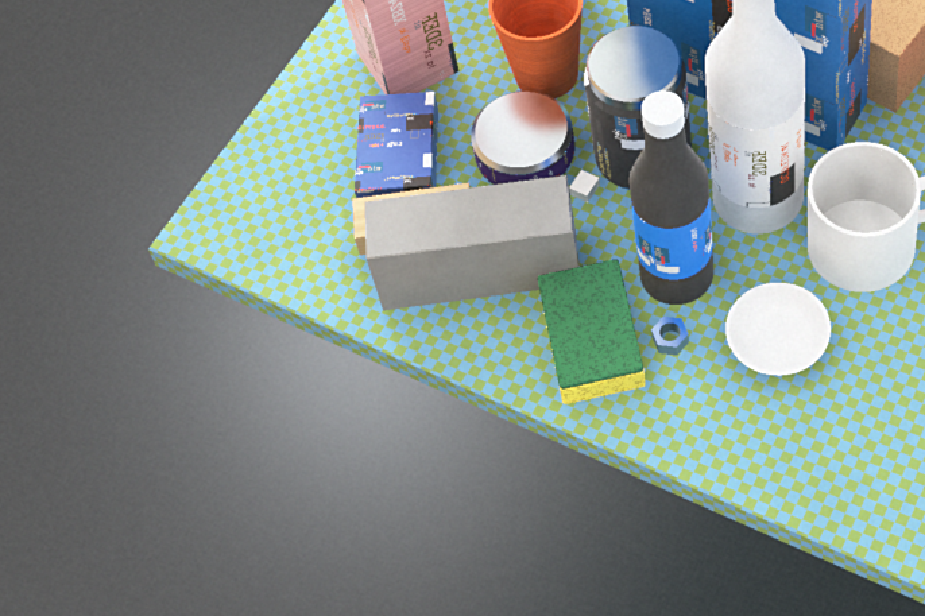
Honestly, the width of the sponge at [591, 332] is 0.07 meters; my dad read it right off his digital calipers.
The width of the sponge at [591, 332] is 0.07 meters.
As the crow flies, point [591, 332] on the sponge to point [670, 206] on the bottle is 0.15 meters.
